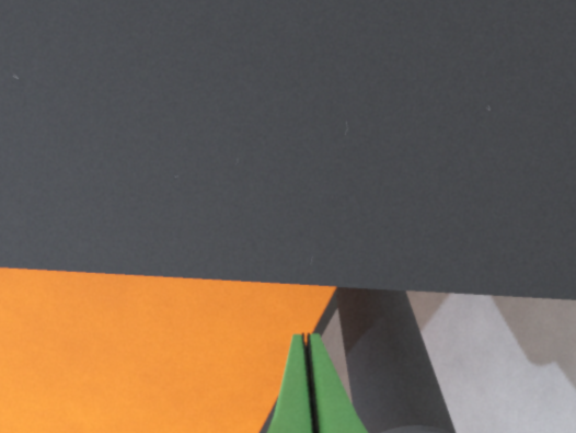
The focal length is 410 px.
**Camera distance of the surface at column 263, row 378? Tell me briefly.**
Looks like 341 millimeters.

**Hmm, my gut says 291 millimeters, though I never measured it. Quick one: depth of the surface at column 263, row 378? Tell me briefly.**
341 millimeters or so.

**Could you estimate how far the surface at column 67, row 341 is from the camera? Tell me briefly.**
That's 312 millimeters.

